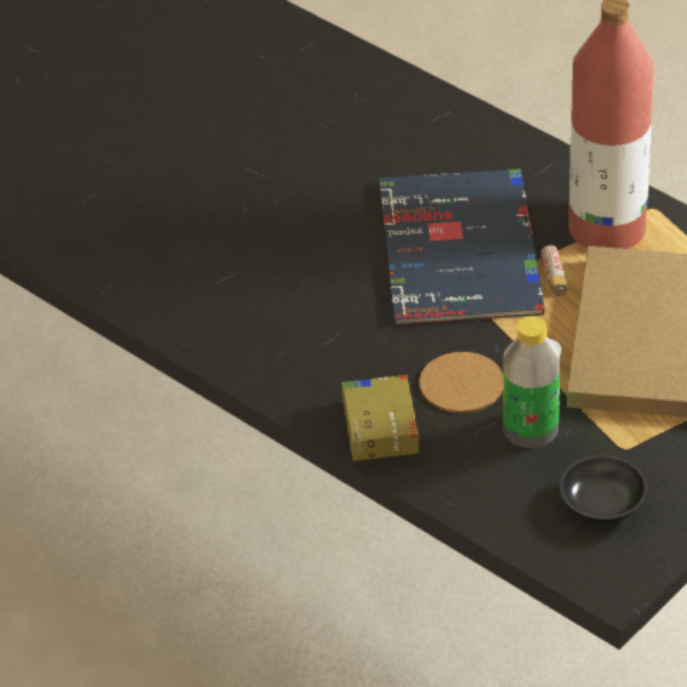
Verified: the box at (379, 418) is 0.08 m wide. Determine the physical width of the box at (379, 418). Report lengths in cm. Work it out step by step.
Actual span: about 8.0 cm (your figure)
There's nothing to calculate: the width is 8.0 cm.
